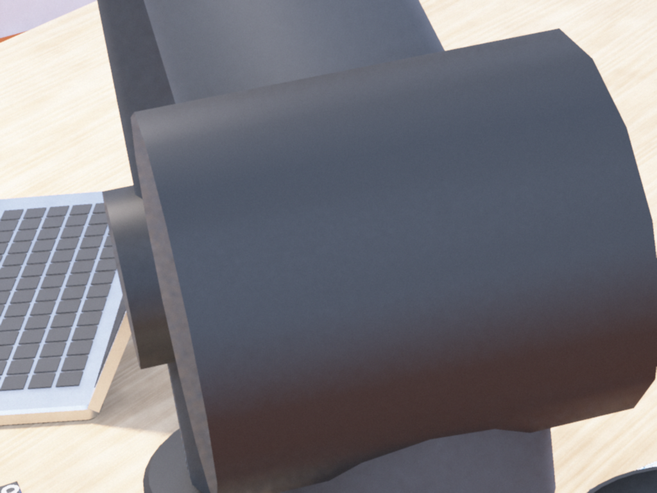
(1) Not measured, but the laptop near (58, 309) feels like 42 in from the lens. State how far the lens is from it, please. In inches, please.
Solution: About 45.3 in
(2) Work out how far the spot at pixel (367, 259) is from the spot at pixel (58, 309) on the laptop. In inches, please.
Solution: About 32.6 in
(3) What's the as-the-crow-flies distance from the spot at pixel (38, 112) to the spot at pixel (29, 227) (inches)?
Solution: About 10.3 in
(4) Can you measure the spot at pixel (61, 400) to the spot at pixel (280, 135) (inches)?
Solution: About 28.3 in
